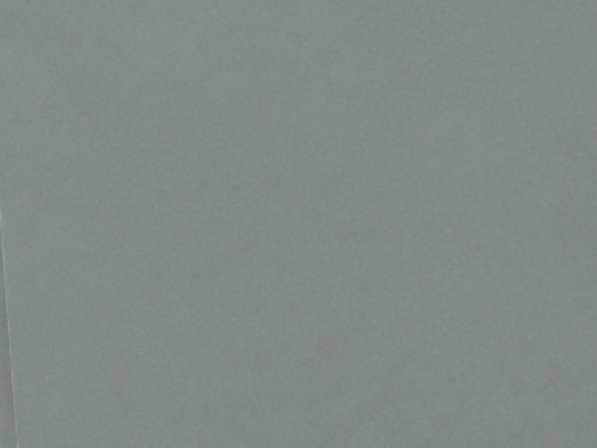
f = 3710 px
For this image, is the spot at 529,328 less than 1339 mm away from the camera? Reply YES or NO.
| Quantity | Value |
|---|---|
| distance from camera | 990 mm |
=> YES
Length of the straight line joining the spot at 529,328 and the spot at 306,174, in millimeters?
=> around 100 mm
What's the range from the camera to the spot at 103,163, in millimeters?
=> around 905 mm
